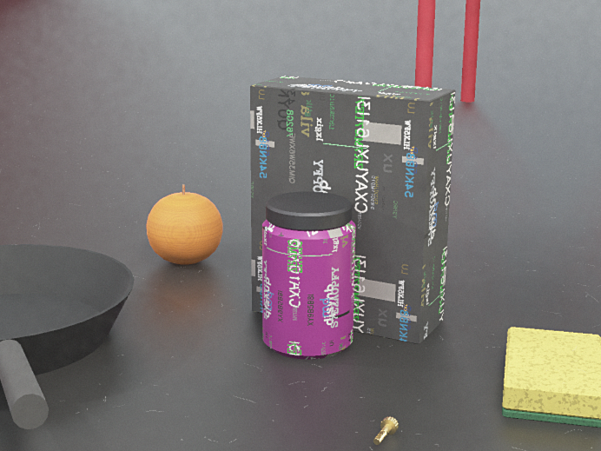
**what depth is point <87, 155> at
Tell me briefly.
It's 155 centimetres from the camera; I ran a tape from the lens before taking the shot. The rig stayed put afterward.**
The z-distance from the camera to point <87, 155> is 155 centimetres.

